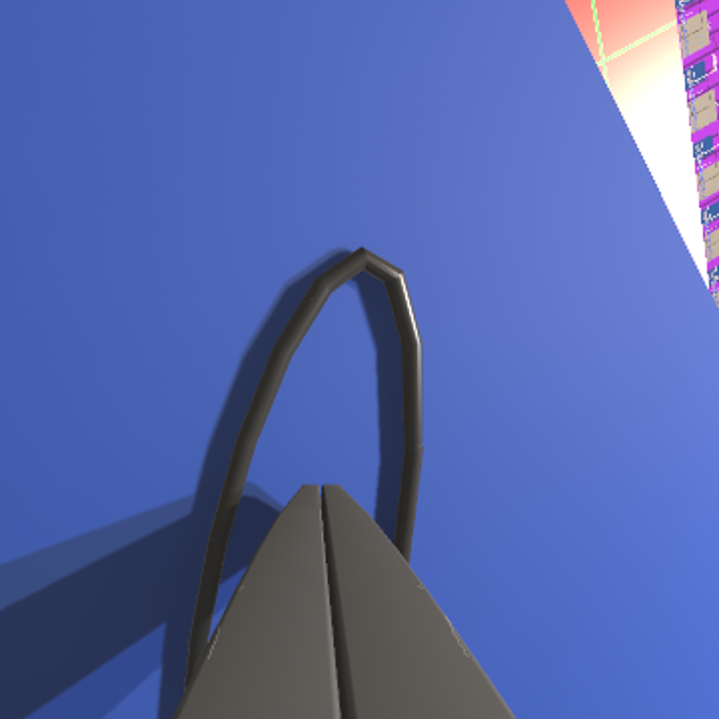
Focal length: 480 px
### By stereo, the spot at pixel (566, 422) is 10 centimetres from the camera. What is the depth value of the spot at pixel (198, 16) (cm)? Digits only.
6.2

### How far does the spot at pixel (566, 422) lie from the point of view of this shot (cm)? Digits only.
10

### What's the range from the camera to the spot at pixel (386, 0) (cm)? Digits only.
7.2

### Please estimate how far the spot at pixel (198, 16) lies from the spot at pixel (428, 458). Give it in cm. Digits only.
7.3

